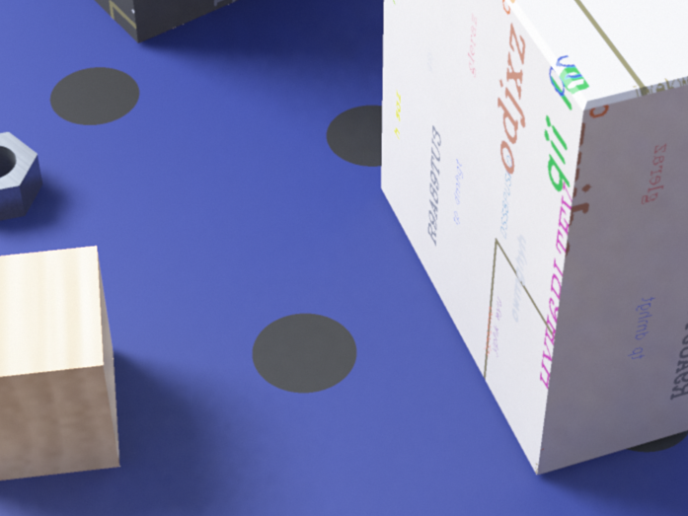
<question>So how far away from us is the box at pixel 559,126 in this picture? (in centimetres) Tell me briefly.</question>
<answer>Estimated at 23.2 centimeters.</answer>
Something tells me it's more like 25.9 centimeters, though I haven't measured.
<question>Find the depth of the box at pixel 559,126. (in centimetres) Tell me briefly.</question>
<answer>About 23.2 centimeters from the camera.</answer>
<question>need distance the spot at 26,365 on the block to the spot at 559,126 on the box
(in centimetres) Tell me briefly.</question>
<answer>Around 9.3 centimeters, point to point.</answer>
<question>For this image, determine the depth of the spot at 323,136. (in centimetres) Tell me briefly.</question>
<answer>About 34.1 centimeters from the camera.</answer>
